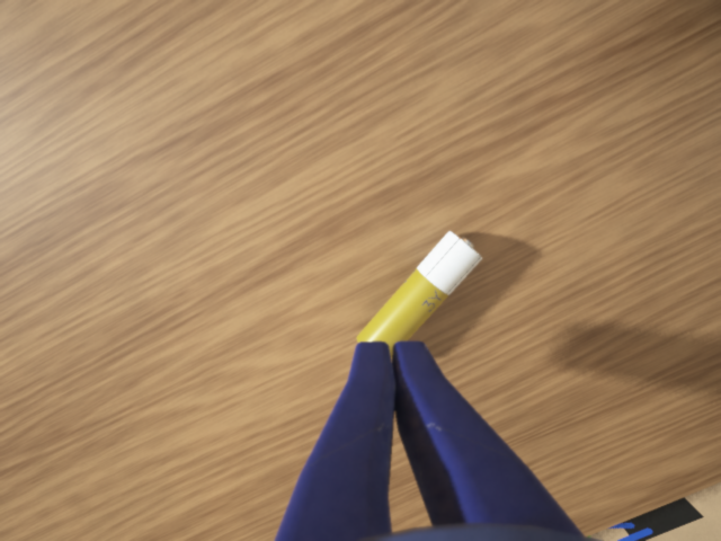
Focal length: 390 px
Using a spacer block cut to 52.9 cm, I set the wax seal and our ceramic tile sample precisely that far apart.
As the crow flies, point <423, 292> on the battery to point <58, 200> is 12.8 cm.
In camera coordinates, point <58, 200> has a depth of 13.3 cm.
